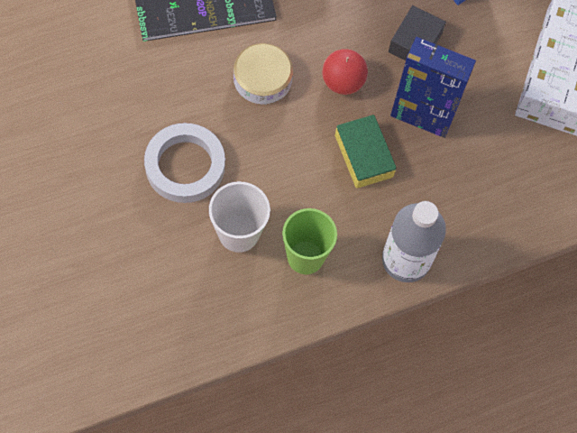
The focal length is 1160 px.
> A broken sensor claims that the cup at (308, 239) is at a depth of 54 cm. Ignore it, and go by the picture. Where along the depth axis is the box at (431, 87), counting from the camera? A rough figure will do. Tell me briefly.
156 cm from the camera.
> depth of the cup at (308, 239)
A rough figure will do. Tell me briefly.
It's roughly 159 cm from the lens.
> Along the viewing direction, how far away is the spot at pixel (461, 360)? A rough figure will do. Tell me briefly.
Depth: 223 cm.
